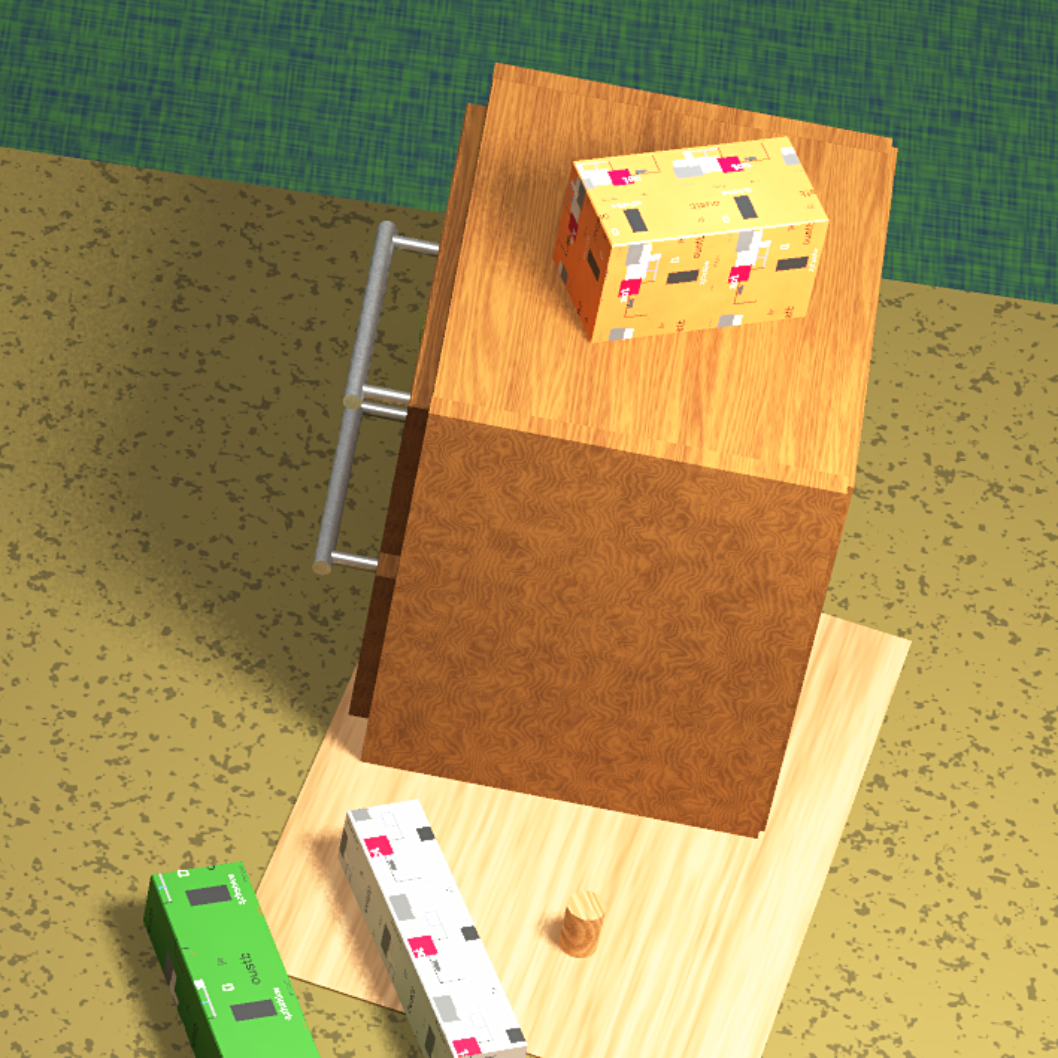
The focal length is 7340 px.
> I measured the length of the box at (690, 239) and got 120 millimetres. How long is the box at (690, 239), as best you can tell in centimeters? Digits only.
12
